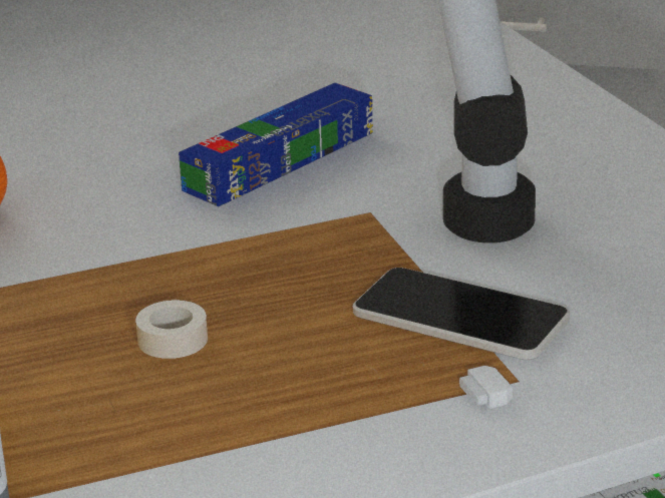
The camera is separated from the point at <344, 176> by 1.6 m.
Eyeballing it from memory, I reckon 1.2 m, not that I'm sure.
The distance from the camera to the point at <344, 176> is 1.6 m.
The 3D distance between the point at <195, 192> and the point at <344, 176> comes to 0.13 m.
